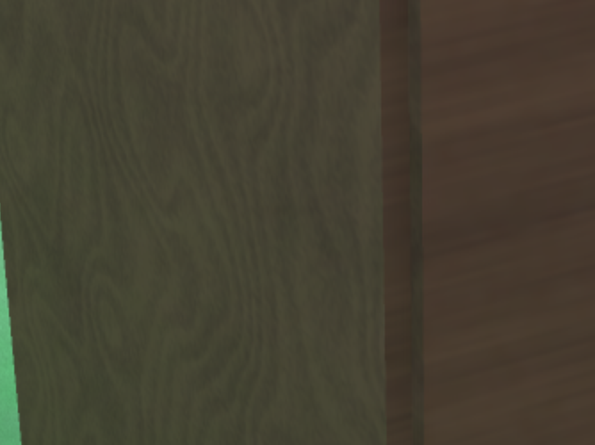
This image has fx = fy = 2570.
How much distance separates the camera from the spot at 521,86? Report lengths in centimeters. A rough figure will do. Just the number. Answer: 35
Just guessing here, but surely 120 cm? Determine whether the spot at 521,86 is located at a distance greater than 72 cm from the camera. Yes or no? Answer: no
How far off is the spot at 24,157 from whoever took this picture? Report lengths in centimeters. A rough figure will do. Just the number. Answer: 50
